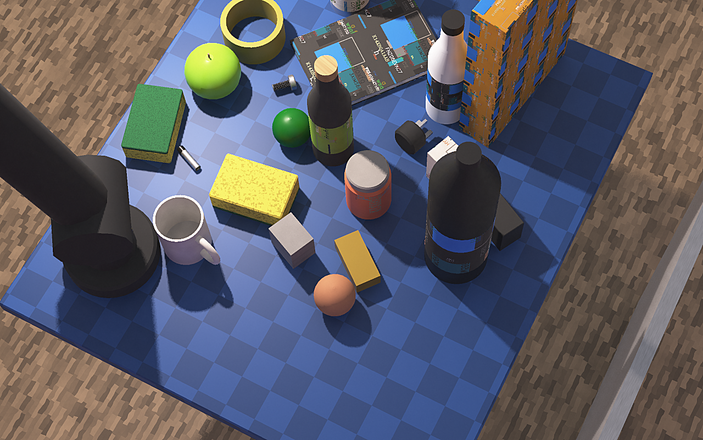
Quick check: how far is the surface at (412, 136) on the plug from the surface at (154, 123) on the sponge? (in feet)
1.2 ft
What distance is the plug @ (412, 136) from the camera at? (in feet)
5.8 ft
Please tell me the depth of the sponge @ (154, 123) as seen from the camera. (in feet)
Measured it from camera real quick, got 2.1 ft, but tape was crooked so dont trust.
5.9 ft
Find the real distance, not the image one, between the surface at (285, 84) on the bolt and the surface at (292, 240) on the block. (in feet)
0.9 ft
